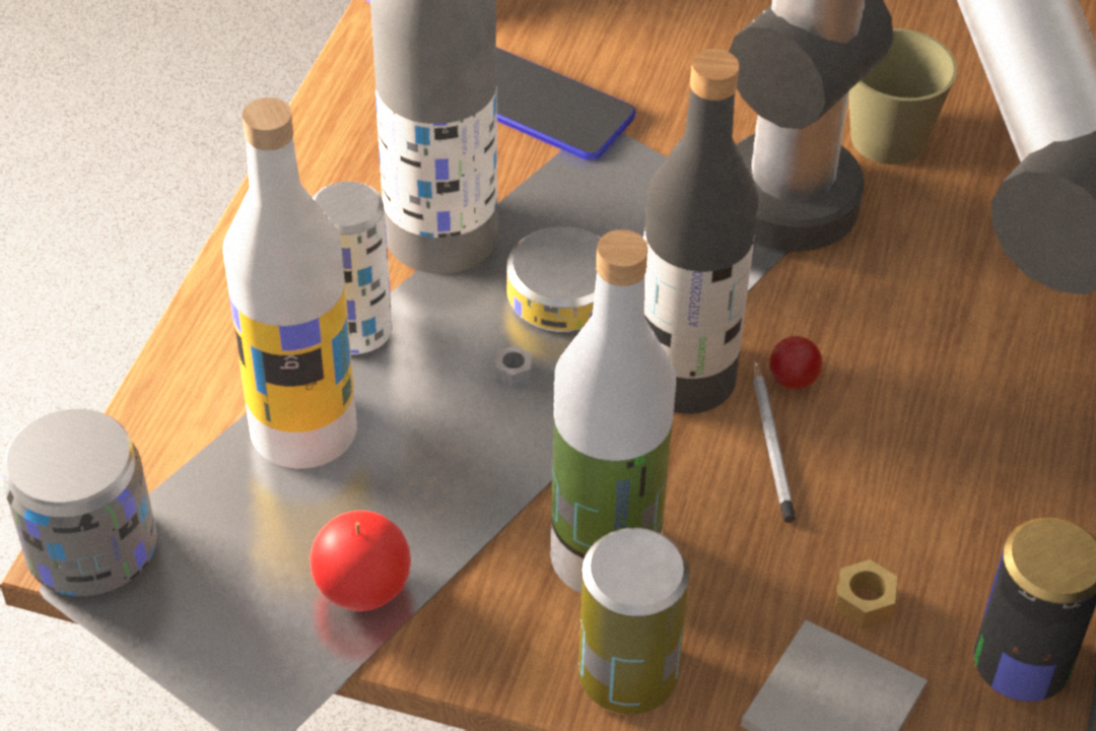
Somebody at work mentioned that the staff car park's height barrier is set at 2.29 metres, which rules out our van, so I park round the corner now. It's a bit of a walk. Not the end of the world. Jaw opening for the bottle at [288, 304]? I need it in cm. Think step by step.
Distance ~ 135.3 cm
Endpoints: (230, 289), (343, 276)
Apparent size = sqrt((343 - 230)**2 + (289 - 276)**2) = 114 px
Focal length ~ 2070 px
Real size = distance * apparent size / focal length = 135.3 * 114 / 2070 = 7.5 cm
